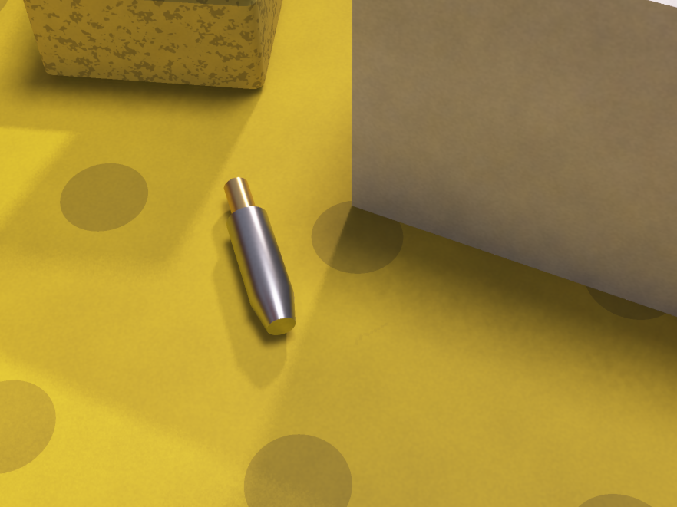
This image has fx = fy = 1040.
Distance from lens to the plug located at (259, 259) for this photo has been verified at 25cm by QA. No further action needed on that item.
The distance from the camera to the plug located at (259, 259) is 25cm.
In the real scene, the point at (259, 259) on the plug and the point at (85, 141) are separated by 7.2cm, point to point.
